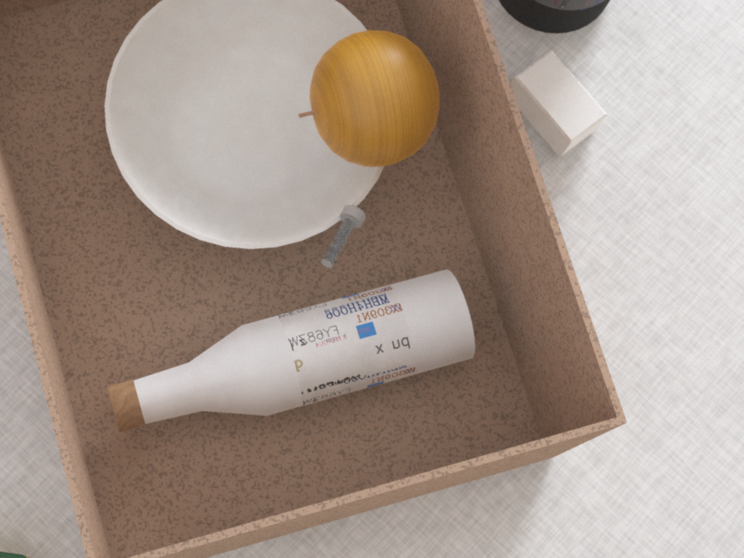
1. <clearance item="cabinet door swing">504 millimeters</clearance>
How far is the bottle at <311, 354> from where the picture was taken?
around 895 millimeters
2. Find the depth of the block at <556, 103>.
around 971 millimeters
